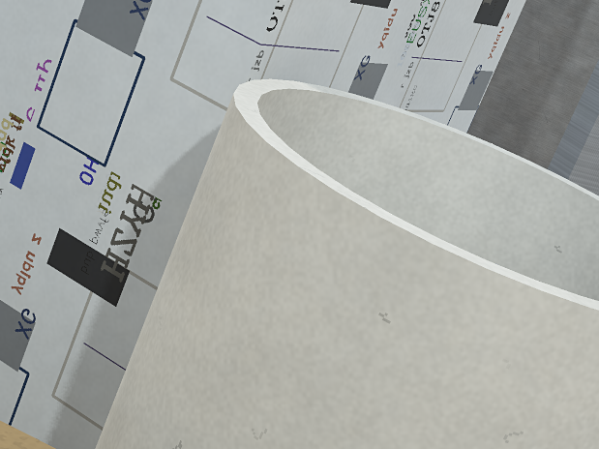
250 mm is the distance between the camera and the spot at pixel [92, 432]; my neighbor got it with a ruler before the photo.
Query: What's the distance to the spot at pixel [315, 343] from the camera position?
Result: 170 mm
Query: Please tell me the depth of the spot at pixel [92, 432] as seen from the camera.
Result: 250 mm
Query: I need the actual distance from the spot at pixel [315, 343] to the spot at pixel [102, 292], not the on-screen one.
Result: 86 mm
